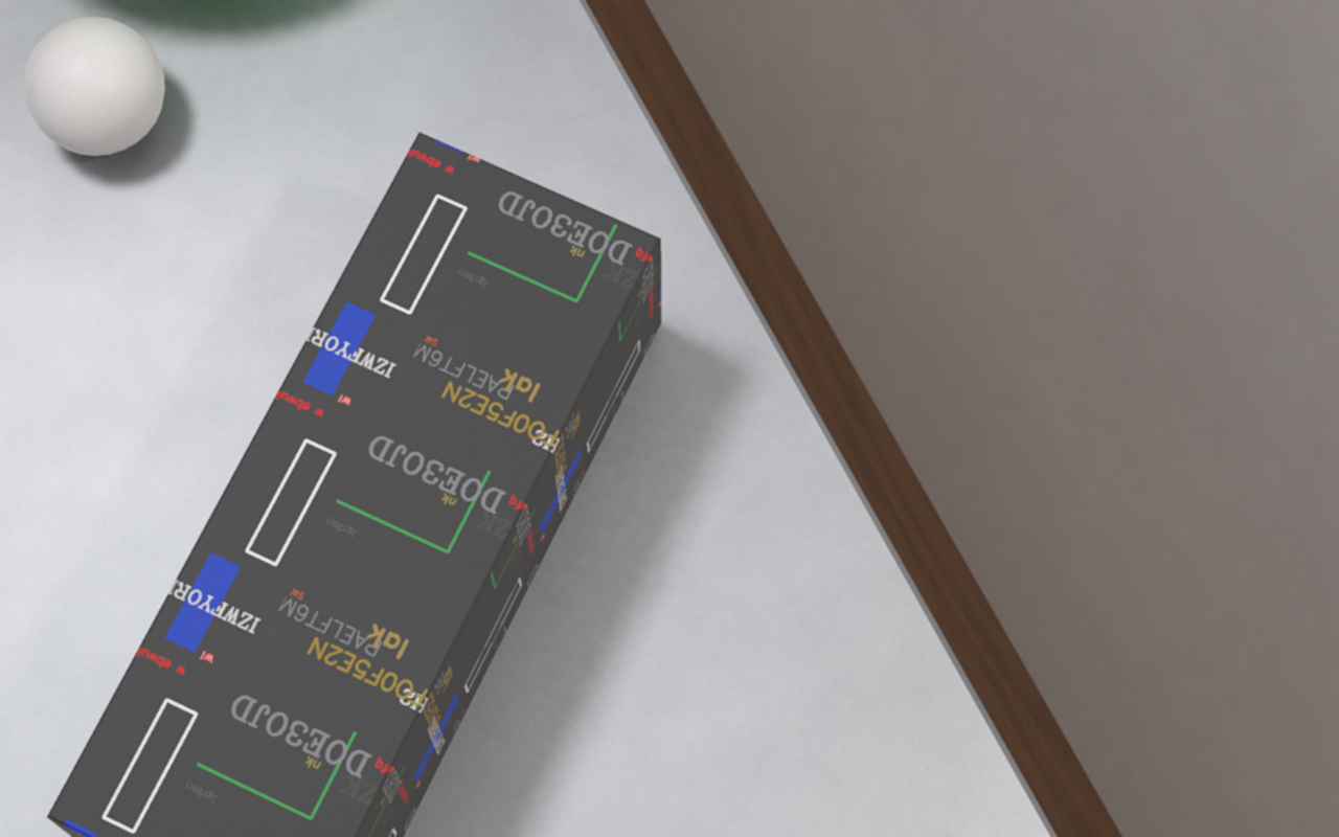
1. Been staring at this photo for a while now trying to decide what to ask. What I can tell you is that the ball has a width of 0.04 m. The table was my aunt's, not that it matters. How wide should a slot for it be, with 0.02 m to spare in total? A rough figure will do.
0.06 m
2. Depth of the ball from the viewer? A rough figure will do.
0.79 m
